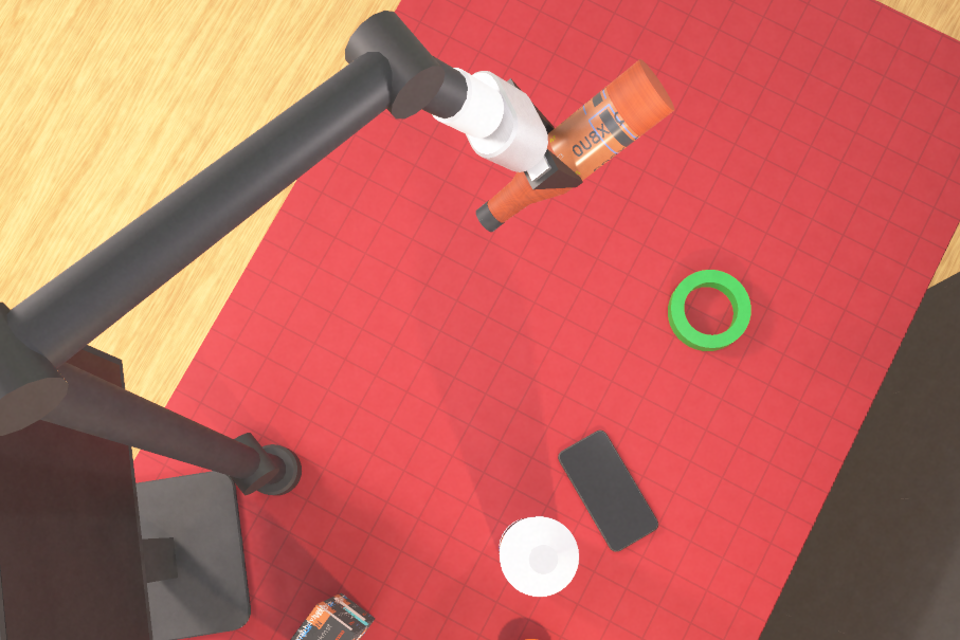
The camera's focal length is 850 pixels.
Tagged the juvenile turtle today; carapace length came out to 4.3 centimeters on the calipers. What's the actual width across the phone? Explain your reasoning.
Depth ≈ 117.5 cm
Edge pixels: (585, 504), (631, 477)
Size in pixels = √((631 - 585)² + (504 - 477)²) = 53 px
Real size = depth × size in pixels / focal length = 117.5 × 53 / 850 = 7.3 cm
